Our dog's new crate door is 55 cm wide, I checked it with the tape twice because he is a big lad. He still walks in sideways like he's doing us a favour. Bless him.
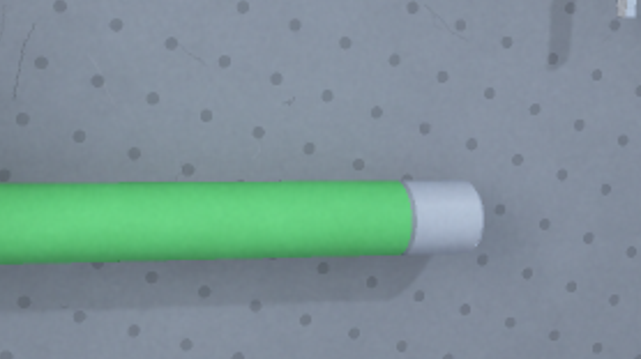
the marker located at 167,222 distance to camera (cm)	17.2
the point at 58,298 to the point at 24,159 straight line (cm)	2.6
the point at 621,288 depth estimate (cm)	22
